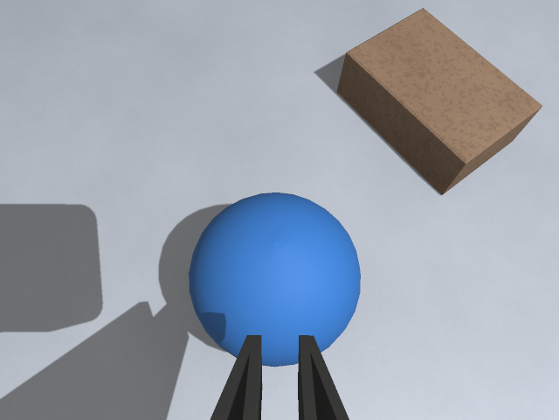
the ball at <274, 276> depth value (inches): 5
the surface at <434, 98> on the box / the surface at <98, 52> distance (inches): 6
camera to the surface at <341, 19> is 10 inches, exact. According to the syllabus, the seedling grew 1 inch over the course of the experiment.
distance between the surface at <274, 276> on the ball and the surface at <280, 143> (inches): 4
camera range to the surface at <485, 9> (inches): 10
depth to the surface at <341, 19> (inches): 10
